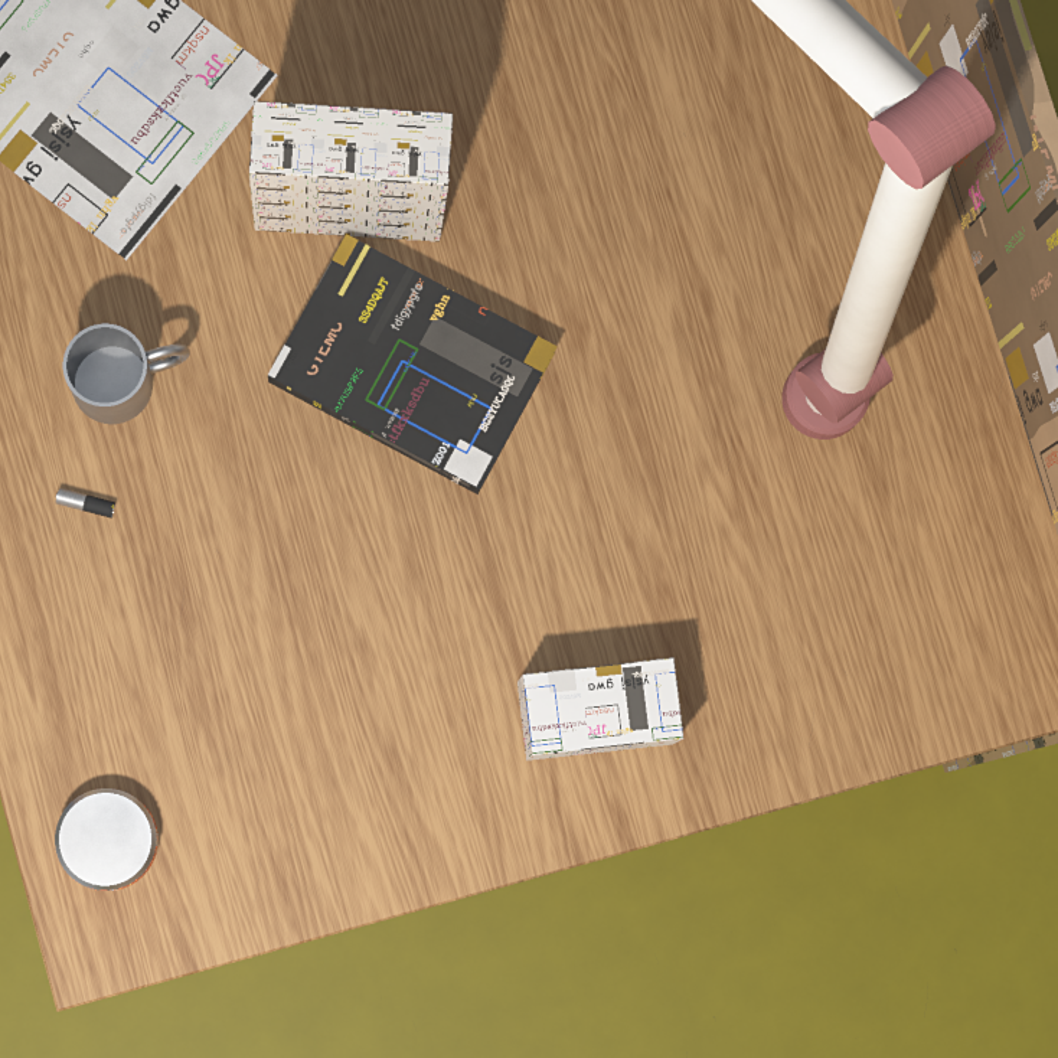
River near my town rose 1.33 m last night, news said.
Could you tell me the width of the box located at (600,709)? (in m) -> approx. 0.07 m
